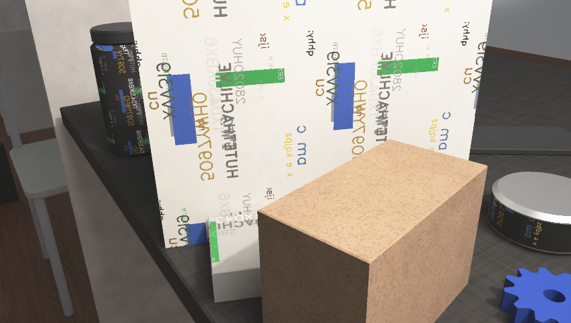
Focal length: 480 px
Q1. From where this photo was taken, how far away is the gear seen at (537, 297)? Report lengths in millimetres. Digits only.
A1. 308

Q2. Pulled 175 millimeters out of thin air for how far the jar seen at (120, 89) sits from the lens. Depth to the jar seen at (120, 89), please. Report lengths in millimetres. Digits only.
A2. 526

